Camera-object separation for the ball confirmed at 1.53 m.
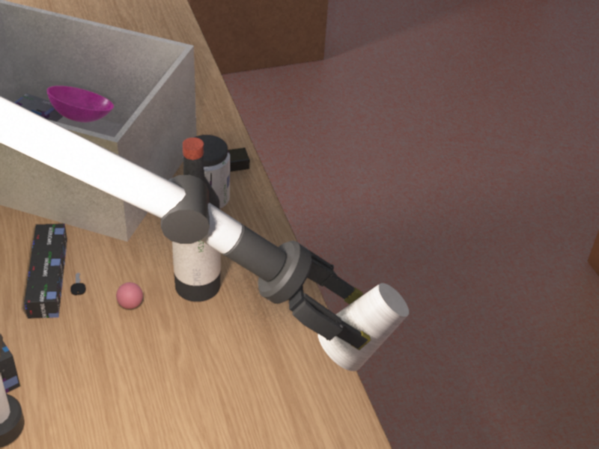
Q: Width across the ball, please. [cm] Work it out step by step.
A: Depth = 153.0 cm (your figure)
Edges: (116, 295), (142, 295)
Size in pixels = 142 - 116 = 26 px
Focal length: about 960 px
Physical size = depth * size in pixels / focal length = 153.0 * 26 / 960 = 4.1 cm
